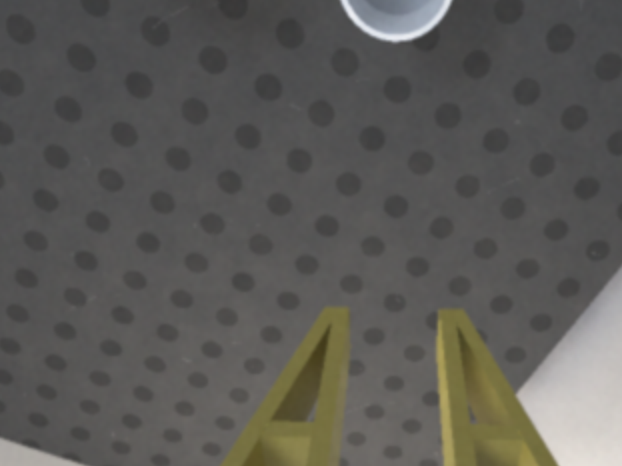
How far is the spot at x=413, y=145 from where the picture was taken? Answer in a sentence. The spot at x=413, y=145 is at a depth of 47 cm.
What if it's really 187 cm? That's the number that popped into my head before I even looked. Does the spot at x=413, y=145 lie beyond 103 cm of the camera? No
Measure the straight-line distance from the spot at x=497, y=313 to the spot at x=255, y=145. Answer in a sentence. The straight-line distance between the spot at x=497, y=313 and the spot at x=255, y=145 is 26 cm.
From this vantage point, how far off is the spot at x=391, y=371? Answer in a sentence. The spot at x=391, y=371 sits 59 cm from the camera.
